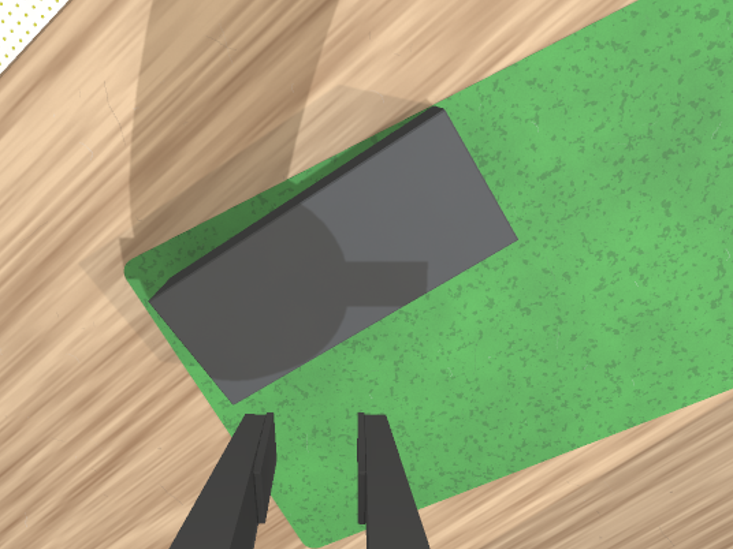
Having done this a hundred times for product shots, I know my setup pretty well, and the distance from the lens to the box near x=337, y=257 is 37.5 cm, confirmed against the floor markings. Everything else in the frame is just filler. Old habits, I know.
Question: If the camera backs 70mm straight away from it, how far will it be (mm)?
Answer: 445mm

